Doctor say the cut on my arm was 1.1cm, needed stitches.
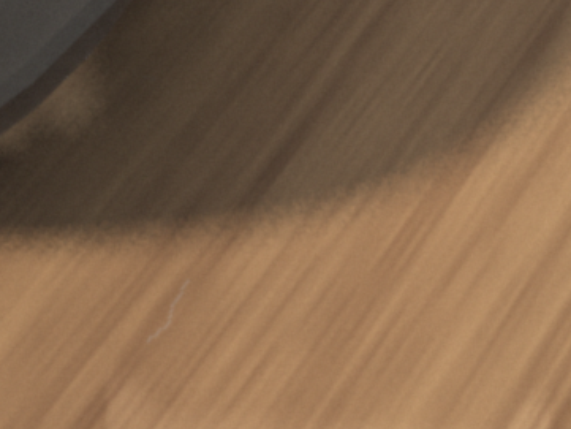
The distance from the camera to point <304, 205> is 15.7cm.
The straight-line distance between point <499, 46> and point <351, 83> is 2.7cm.
